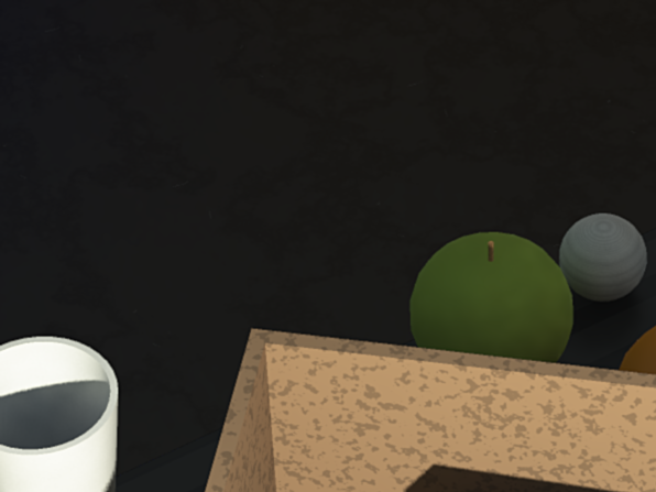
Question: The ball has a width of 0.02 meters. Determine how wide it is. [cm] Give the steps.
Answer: Actual span ≈ 2.0 cm (from the question)
Answer: 2.0 cm
